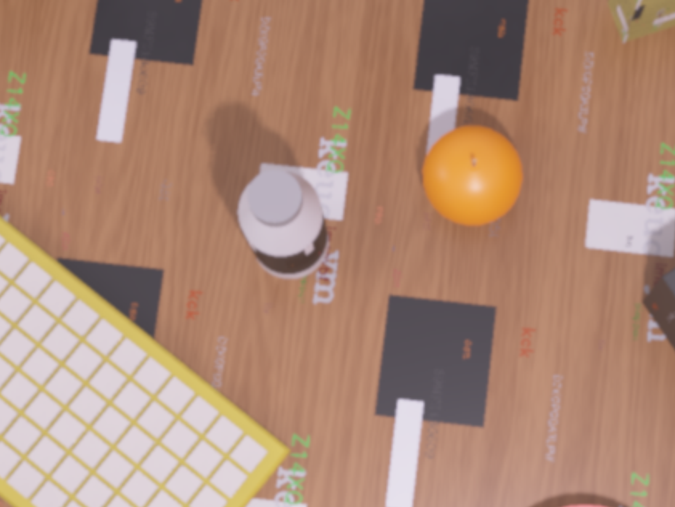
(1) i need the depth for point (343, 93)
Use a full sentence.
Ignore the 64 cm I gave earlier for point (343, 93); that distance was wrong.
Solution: The distance from the camera to point (343, 93) is 111.3 cm.
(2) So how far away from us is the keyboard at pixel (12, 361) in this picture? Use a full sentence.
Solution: Measured from the camera, the keyboard at pixel (12, 361) is 107.6 cm away.
